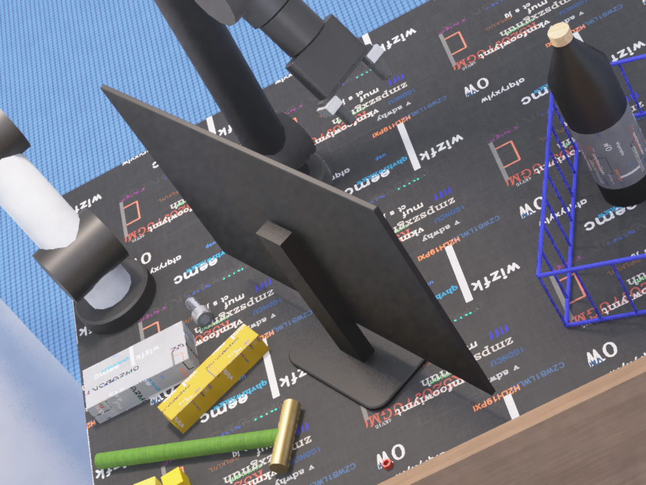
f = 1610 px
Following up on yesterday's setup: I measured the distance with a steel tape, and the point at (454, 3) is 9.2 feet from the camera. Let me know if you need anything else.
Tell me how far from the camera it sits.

9.2 feet

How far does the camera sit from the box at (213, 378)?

Around 7.9 feet

